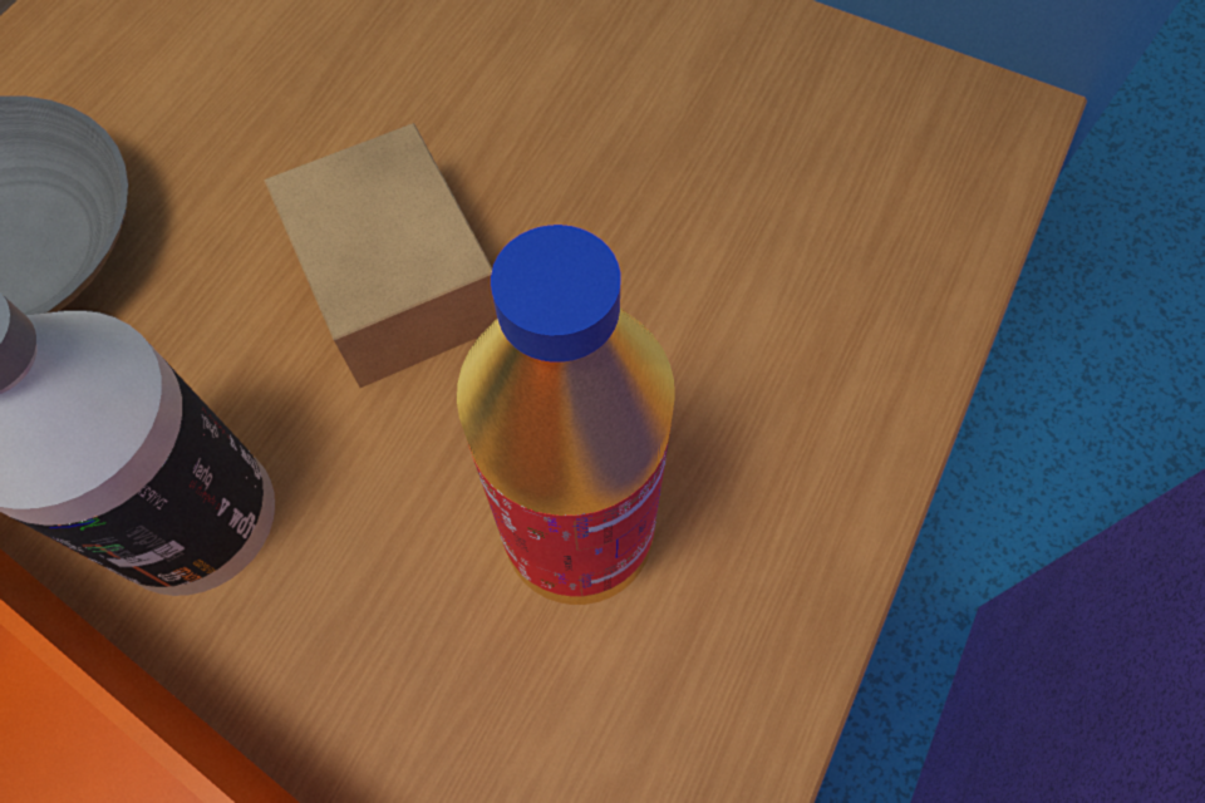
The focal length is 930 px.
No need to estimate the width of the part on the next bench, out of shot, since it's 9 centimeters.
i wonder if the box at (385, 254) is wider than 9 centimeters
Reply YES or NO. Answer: NO
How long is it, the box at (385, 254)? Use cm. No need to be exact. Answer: 10
